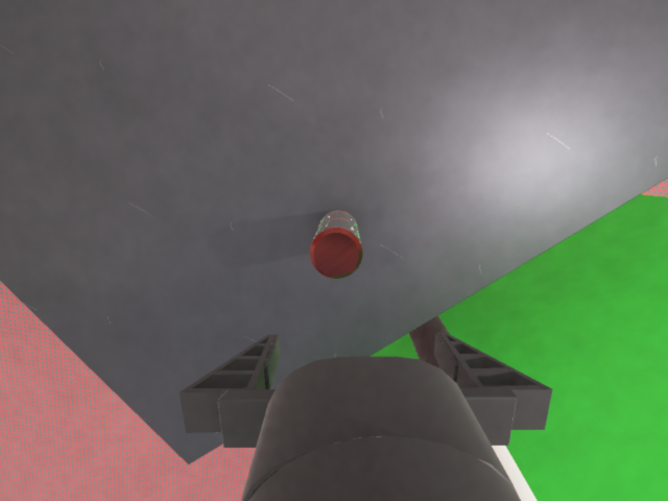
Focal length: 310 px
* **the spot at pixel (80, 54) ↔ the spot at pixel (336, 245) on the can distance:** 16.1 inches
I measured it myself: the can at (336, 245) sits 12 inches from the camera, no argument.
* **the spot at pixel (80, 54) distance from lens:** 15.3 inches
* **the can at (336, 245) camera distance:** 12 inches
